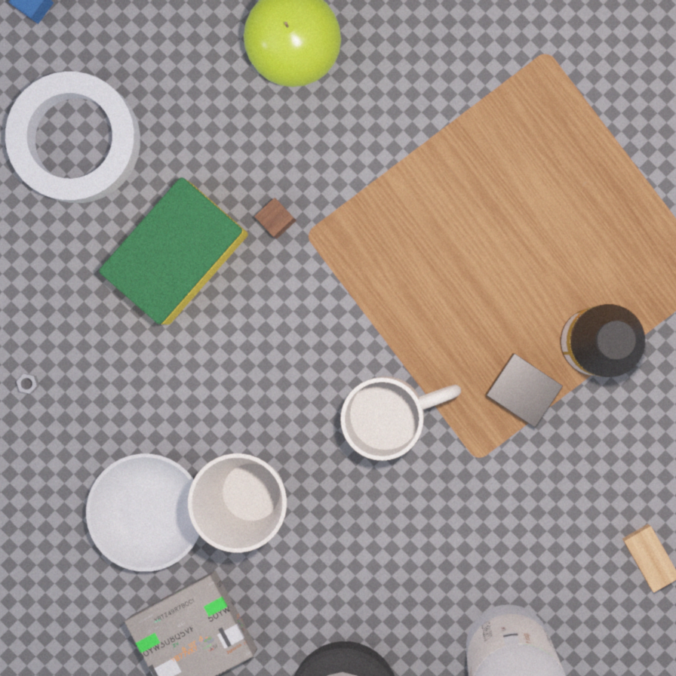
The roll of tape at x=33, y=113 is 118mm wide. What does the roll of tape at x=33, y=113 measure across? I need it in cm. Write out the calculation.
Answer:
Actual size ≈ 11.8 cm (your figure)
Answer: 11.8 cm
